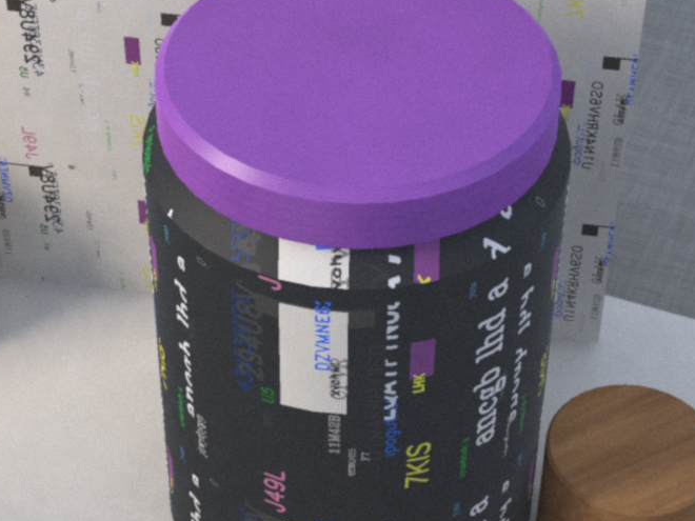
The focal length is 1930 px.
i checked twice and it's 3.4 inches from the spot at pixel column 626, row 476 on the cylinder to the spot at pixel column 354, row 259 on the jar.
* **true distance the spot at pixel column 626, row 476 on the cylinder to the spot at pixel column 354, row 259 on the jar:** 3.4 inches
